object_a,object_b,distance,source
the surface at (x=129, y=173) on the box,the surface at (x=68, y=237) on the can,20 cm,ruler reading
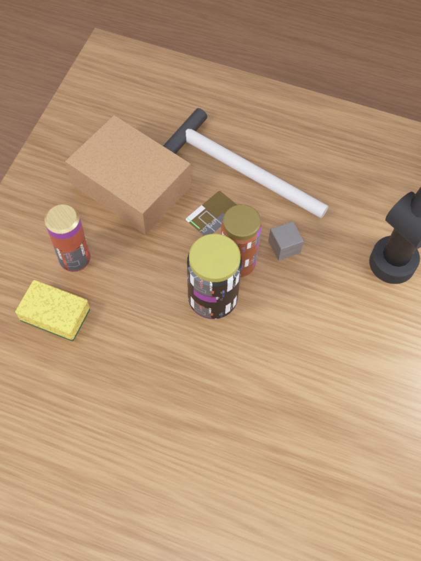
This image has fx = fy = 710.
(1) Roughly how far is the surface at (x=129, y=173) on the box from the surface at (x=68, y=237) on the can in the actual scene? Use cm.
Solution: 20 cm
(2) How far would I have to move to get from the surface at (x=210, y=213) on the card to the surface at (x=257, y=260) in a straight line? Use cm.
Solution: around 13.6 cm
